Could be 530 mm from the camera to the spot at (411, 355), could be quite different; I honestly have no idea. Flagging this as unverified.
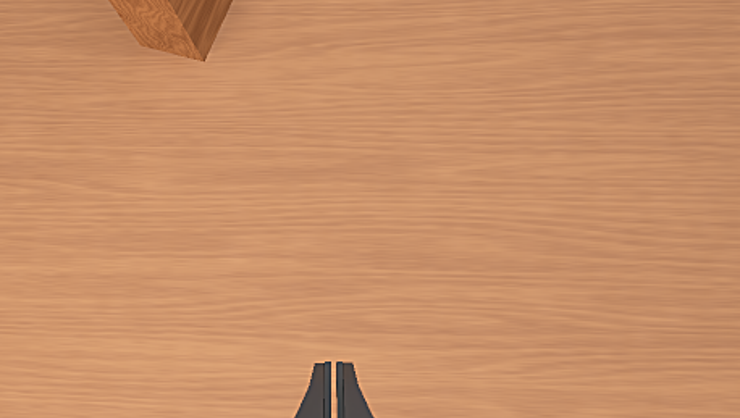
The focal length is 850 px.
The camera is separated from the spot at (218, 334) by 409 mm.
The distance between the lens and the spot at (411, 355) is 394 mm.
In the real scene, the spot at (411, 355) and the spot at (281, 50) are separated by 181 mm, point to point.
